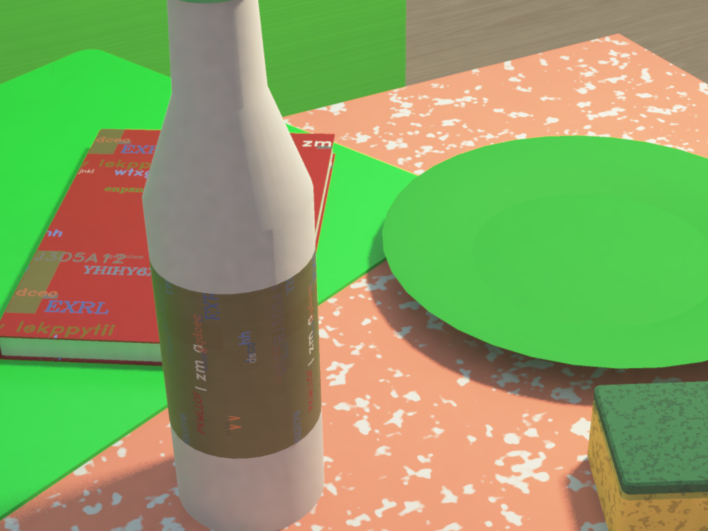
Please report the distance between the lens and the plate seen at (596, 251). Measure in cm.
About 65.5 cm.
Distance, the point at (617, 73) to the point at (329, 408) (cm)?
About 38 cm, straight-line.
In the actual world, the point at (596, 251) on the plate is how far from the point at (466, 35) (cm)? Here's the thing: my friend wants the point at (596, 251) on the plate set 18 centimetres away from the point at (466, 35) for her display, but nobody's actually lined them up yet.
~193.3 cm
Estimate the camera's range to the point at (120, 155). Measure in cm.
It's roughly 72.7 cm from the lens.
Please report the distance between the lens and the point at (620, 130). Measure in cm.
Around 77.7 cm.
